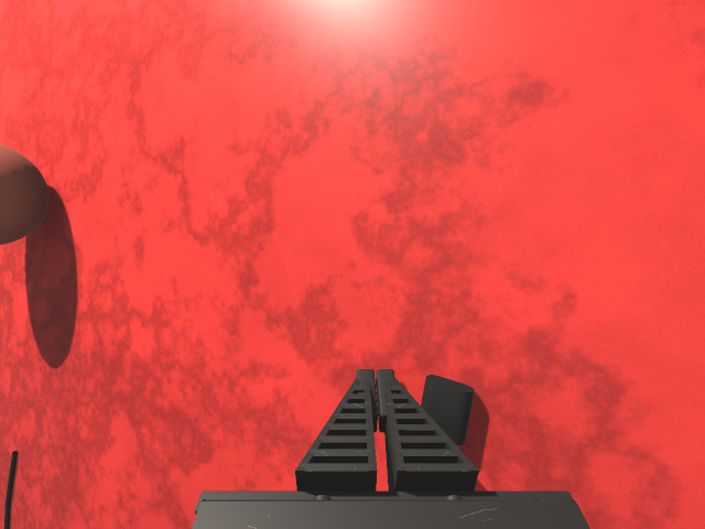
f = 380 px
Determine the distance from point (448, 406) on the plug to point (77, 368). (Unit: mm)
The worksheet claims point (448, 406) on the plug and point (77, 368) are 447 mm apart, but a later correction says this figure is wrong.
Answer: about 264 mm
